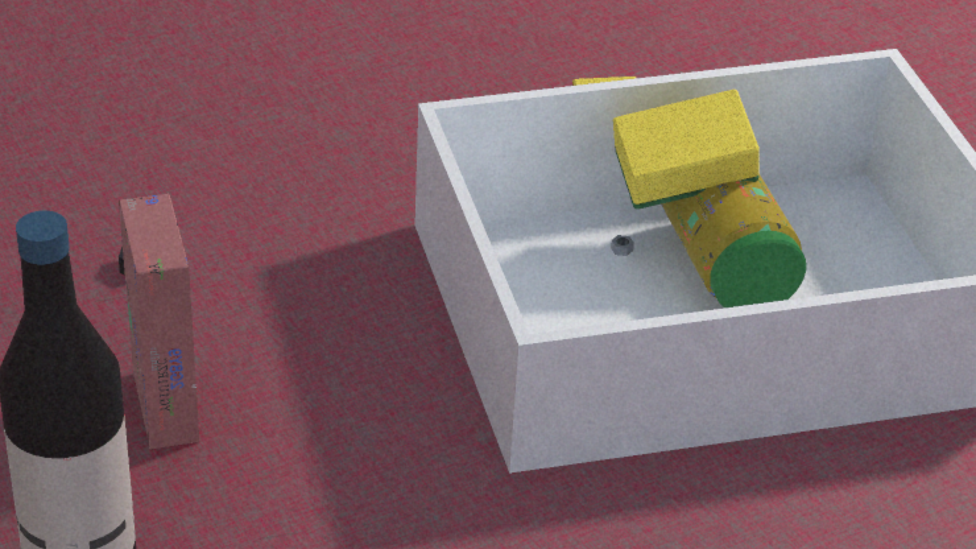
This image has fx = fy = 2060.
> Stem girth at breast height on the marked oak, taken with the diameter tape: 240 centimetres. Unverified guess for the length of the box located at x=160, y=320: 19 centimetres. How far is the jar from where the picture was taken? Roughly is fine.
155 centimetres
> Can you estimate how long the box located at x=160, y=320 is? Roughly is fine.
18 centimetres
